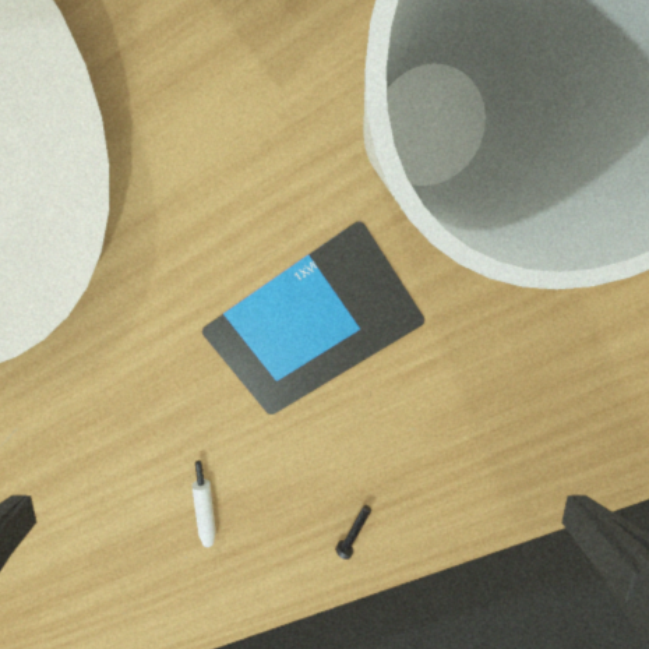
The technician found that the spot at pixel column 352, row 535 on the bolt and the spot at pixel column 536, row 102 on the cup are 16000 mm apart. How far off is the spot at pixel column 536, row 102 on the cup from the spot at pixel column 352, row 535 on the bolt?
16000 mm can't be right. It looks like about 203 mm.
